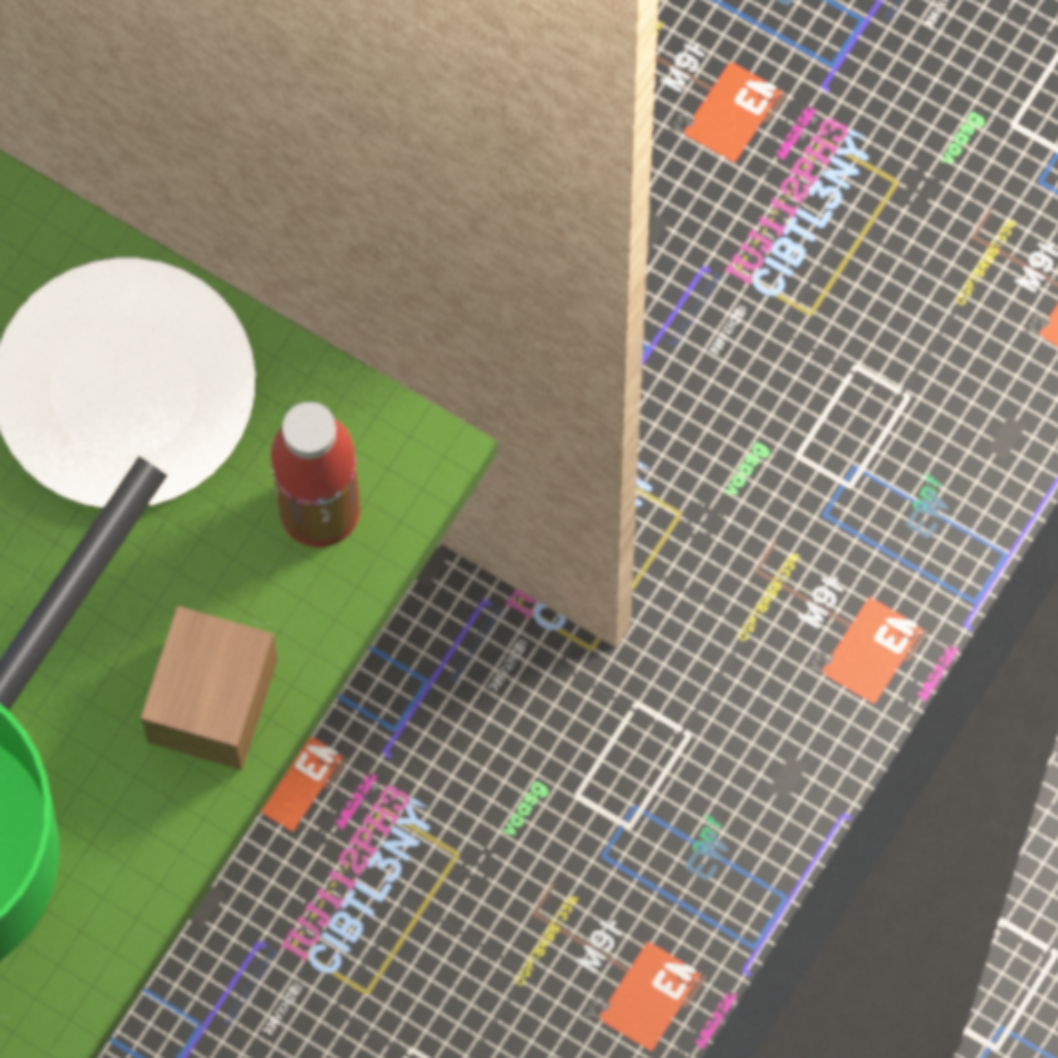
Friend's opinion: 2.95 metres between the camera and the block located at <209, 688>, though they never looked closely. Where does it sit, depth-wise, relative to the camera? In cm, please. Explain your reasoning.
Real span ≈ 6.5 cm
Edges: (156, 670), (261, 704)
Apparent span = √((261 − 156)² + (704 − 670)²) = 110 px
Focal length ≈ 5750 px
Distance from the camera = focal length × real span ÷ apparent span = 5750 × 6.5 ÷ 110 = 339.8 cm
